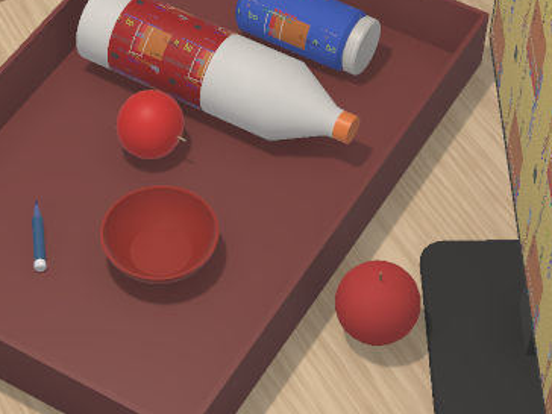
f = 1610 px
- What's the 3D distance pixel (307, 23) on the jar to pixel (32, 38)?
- 29 centimeters
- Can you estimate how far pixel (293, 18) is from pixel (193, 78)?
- 14 centimeters
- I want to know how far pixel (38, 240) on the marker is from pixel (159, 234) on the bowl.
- 12 centimeters
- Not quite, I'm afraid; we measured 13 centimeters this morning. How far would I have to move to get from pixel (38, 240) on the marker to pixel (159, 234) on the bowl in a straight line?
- 13 centimeters
